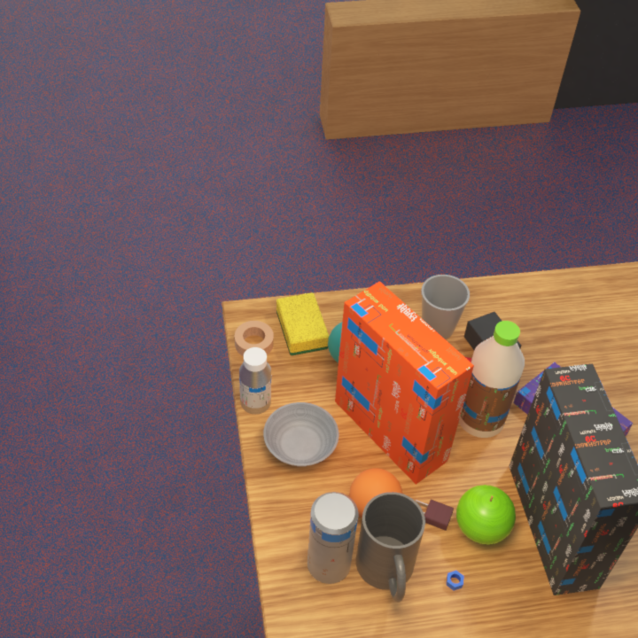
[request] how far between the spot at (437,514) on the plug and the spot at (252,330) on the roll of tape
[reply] ~15 inches
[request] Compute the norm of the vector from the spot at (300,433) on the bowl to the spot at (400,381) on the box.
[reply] ~8 inches
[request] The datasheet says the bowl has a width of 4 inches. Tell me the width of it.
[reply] 4 inches
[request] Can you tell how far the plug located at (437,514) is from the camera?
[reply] ~49 inches
